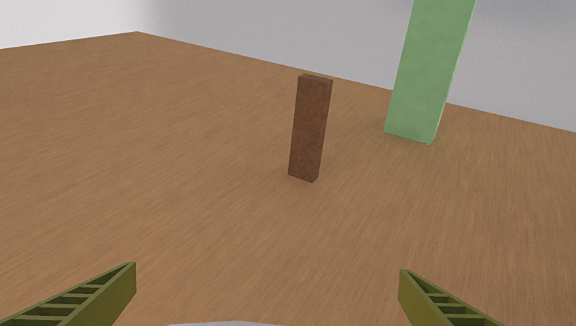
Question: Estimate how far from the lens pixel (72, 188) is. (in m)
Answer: The camera is 2.06 meters from pixel (72, 188).

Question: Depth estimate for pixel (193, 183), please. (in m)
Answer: I'd say 2.22 meters.

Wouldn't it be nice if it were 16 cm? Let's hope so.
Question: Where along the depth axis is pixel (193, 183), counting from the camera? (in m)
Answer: Estimated at 2.22 meters.

